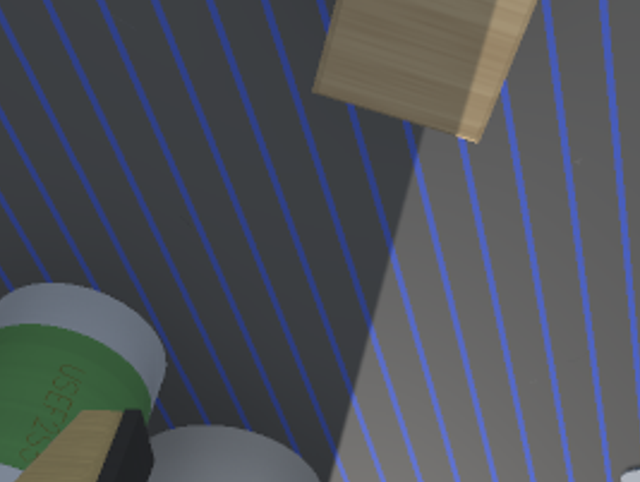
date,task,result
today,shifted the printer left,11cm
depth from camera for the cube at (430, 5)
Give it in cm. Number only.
17
